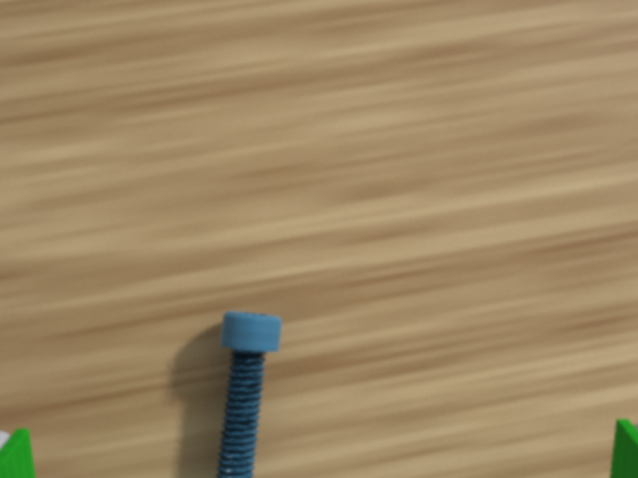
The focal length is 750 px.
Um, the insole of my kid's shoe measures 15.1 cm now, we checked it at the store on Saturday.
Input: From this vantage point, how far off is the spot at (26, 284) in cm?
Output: It's about 12 cm away.
